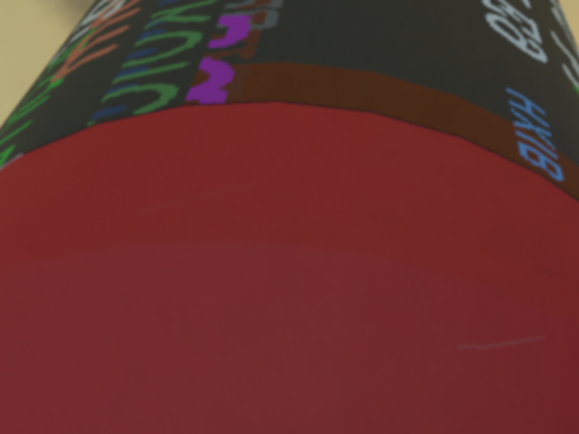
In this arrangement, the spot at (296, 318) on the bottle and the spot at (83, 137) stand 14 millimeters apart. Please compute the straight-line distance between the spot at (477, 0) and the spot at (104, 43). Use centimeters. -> 2cm
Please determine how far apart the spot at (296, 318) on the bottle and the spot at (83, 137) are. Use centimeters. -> 1.4cm
